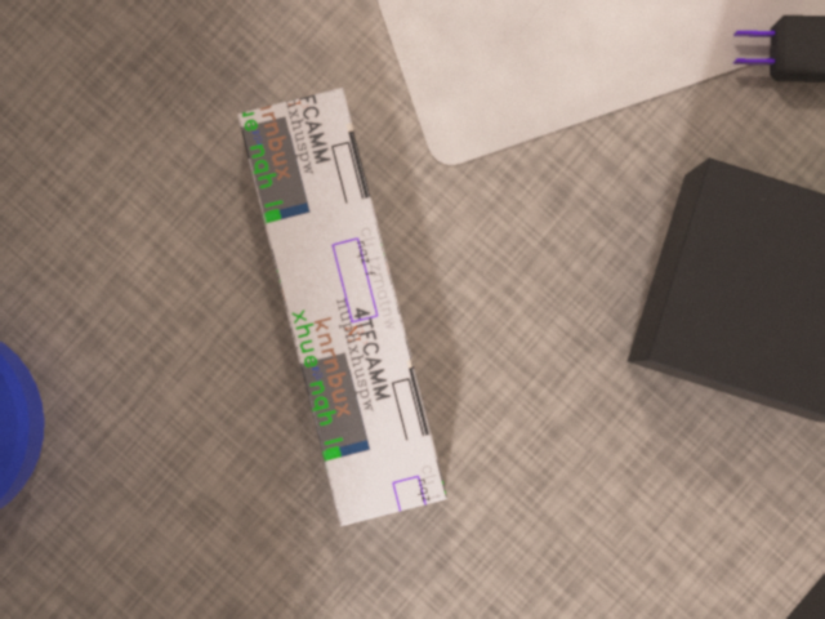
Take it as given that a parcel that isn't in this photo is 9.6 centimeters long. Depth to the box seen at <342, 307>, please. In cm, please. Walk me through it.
Real span ~ 18.1 cm
Edges: (290, 100), (393, 510)
Apparent span = sqrt((393 - 290)**2 + (510 - 100)**2) = 423 px
Focal length ~ 1460 px
Distance from the camera = focal length * real span / apparent span = 1460 * 18.1 / 423 = 62.5 cm
